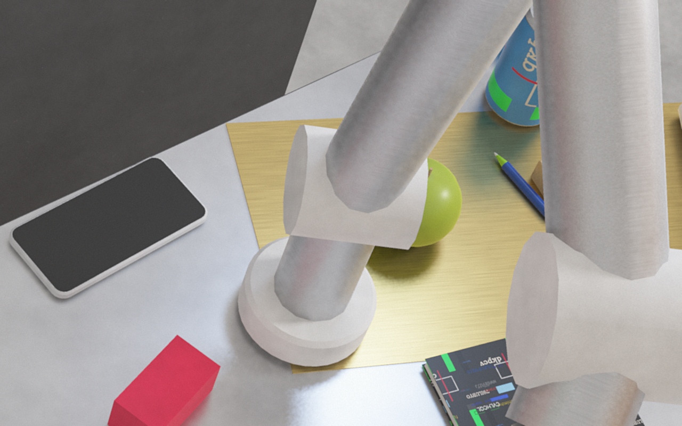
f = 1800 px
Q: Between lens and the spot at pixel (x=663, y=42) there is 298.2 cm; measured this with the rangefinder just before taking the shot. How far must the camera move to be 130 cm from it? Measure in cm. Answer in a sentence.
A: Going by the figure you gave, it's 168.2 cm.
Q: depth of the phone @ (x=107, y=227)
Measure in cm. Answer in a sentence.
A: The depth is 147.7 cm.
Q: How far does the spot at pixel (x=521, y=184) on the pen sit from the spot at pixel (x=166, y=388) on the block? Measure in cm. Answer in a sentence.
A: It comes to 41.5 cm.
